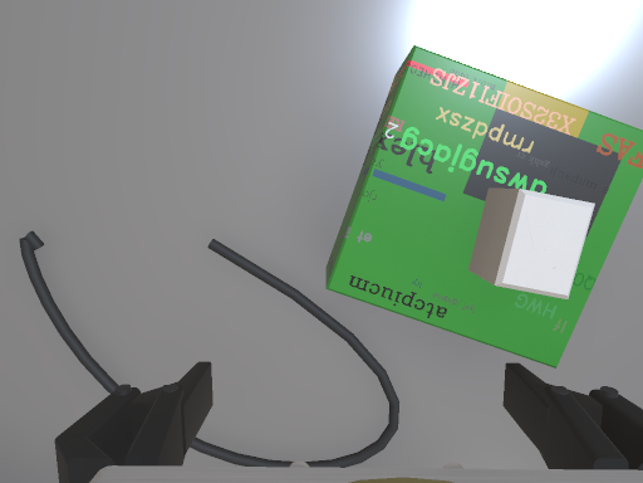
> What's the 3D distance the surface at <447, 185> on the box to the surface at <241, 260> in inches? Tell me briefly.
Around 3.5 inches, point to point.
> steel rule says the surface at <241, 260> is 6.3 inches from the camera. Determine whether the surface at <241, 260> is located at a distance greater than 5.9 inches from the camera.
Yes
